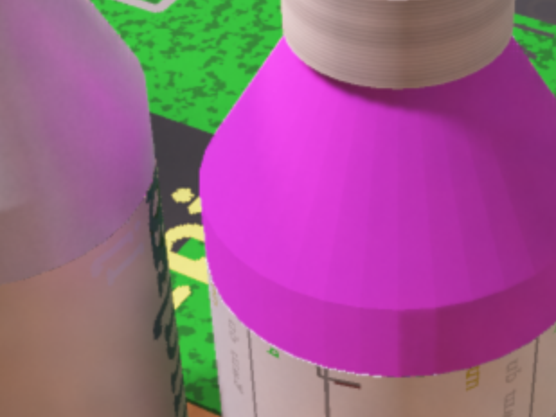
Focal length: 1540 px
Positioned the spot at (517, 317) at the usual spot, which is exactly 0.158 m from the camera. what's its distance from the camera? 0.158 m
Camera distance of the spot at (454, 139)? 0.151 m
